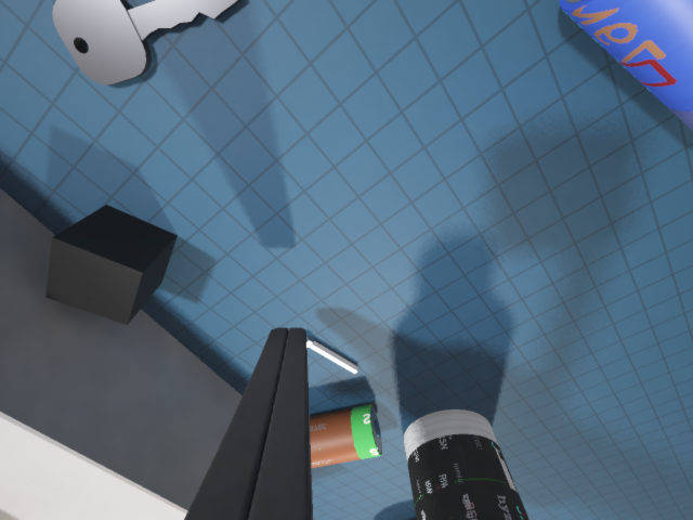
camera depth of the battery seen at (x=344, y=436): 172 mm.
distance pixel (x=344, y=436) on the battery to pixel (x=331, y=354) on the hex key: 48 mm.
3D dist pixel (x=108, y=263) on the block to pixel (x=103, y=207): 30 mm.
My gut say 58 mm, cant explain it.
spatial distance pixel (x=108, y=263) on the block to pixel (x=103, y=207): 30 mm.
